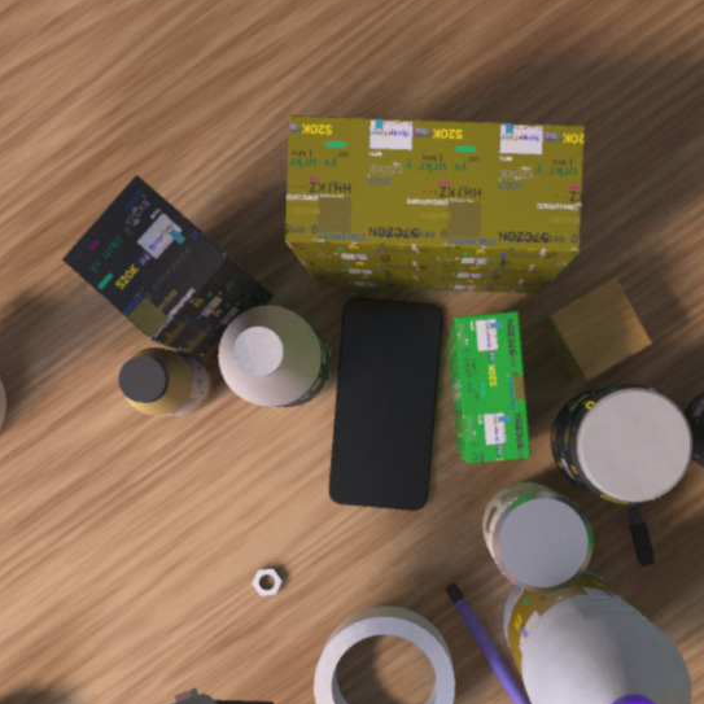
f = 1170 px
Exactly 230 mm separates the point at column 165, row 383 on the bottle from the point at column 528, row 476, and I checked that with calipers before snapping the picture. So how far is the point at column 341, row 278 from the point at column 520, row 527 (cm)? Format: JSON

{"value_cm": 17.6}

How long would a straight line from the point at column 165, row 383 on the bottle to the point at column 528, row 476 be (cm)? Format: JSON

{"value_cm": 23}

